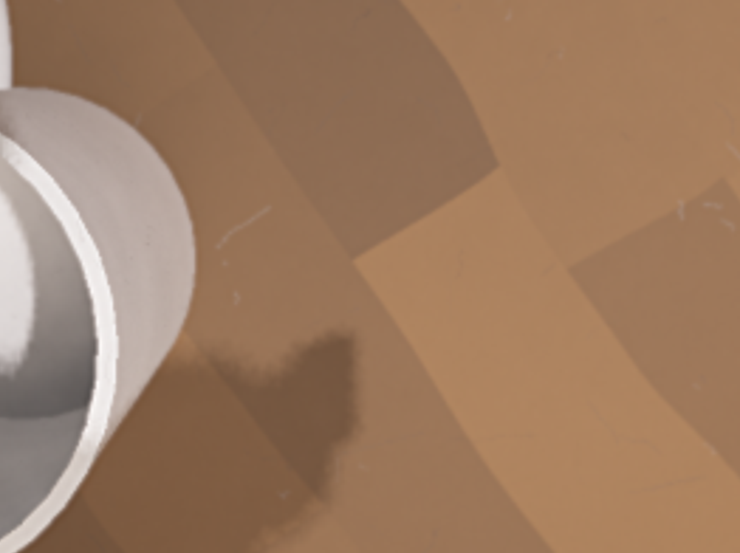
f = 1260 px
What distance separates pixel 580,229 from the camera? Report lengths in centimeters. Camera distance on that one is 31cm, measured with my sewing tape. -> 31 cm
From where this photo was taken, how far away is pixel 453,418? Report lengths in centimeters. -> Around 31.6 cm
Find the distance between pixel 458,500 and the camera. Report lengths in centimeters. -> Around 31.9 cm
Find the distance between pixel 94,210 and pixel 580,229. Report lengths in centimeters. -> Around 13.9 cm
